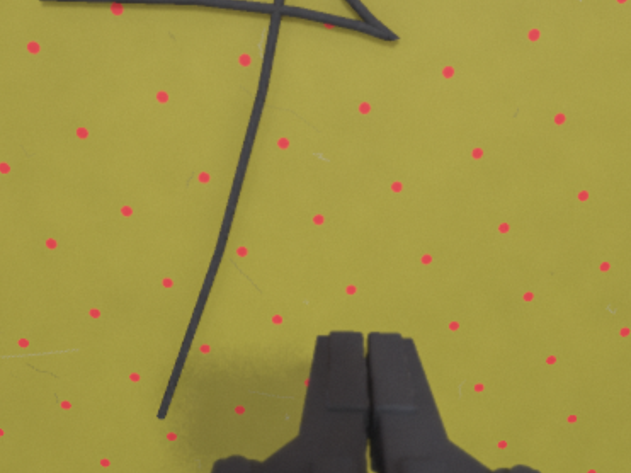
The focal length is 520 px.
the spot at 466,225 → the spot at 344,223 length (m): 0.04
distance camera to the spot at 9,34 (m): 0.16
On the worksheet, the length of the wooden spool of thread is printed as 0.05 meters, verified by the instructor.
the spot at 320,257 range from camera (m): 0.19
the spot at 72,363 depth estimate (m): 0.2
